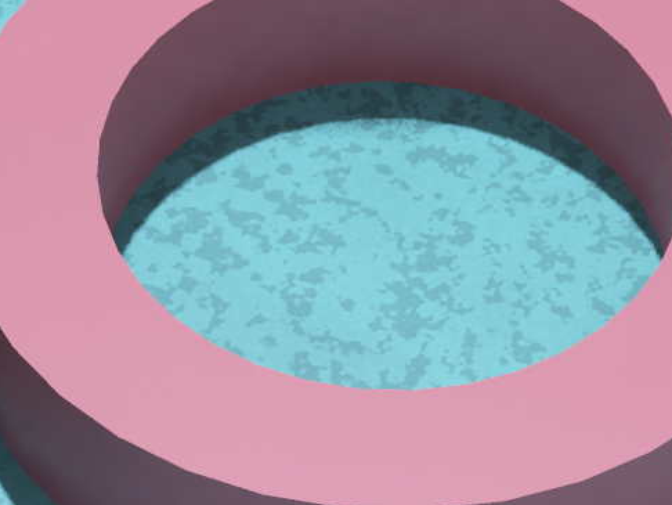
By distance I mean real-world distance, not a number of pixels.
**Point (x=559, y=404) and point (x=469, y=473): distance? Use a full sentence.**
Point (x=559, y=404) and point (x=469, y=473) are 1.6 centimeters apart.

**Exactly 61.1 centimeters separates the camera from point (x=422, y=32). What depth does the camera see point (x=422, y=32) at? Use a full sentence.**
In camera coordinates, point (x=422, y=32) has a depth of 61.1 centimeters.

